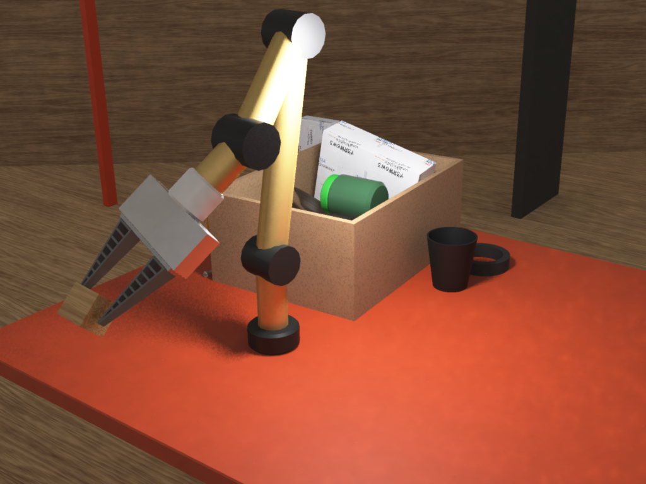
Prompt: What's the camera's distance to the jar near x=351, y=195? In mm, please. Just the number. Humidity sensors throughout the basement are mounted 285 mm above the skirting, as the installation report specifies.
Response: 1447

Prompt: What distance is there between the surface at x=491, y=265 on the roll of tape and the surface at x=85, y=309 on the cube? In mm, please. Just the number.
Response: 768

